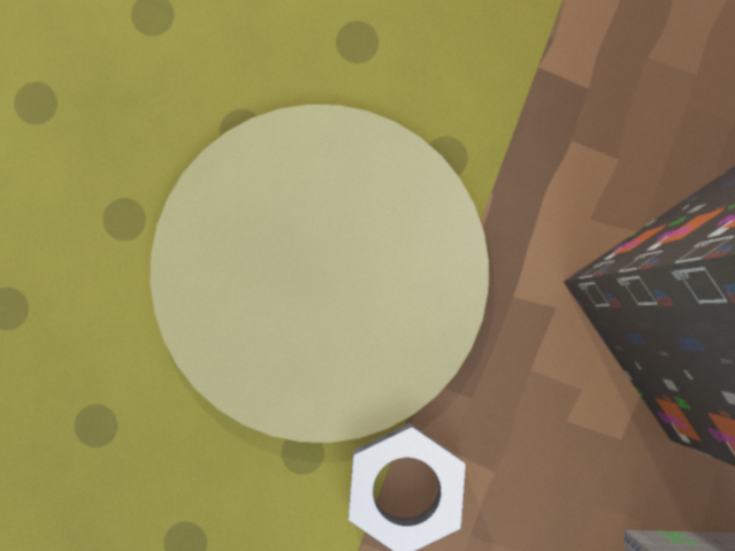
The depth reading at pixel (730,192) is 32.6 centimeters.
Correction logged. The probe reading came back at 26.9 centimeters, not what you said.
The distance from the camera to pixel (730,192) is 26.9 centimeters.
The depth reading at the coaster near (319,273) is 32.7 centimeters.
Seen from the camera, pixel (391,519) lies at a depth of 32.2 centimeters.
